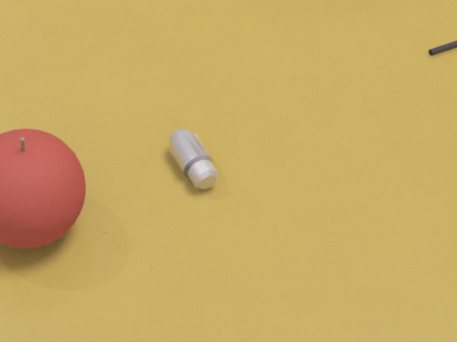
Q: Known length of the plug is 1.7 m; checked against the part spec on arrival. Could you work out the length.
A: That 1.7 m doesn't fit this picture. I'd estimate 1.7 inches.
